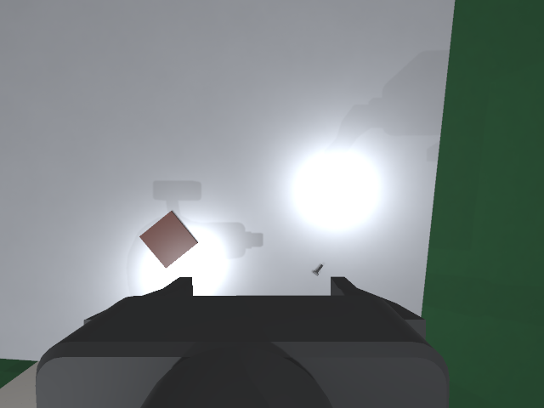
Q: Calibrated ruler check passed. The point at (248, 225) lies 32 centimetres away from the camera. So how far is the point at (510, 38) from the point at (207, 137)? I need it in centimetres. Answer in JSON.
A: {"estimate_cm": 149.5}
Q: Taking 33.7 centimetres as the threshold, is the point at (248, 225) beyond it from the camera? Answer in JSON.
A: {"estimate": false}
